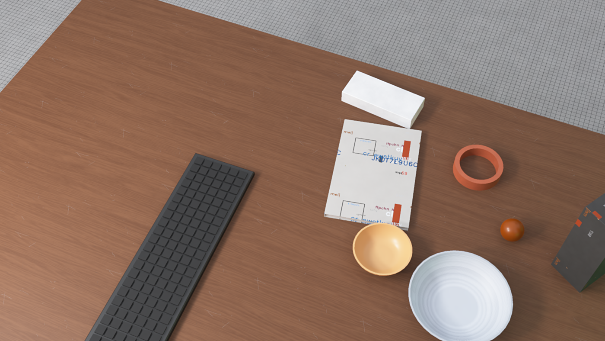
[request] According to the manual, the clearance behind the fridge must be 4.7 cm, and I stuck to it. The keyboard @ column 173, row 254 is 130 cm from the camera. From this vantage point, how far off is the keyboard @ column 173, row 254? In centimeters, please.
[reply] 130 centimetres, as you mentioned.
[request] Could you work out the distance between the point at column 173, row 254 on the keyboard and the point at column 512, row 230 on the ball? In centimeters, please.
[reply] It comes to 62 centimetres.
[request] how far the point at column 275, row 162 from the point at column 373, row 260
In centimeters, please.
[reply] Straight line: 29 centimetres.
